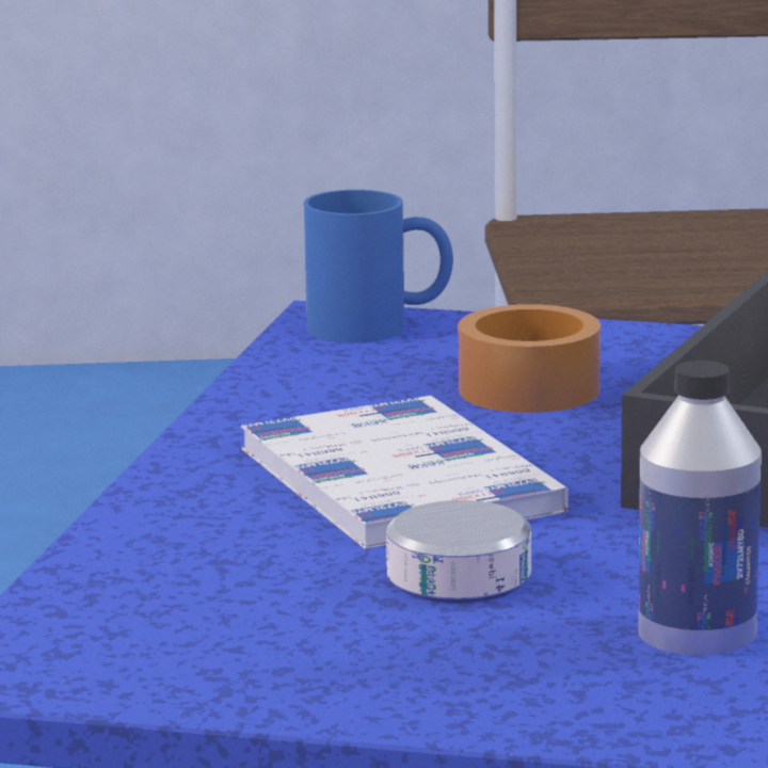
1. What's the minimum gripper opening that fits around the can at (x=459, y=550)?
0.3ft
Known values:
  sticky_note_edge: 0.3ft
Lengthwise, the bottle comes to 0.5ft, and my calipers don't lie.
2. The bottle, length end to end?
0.5ft
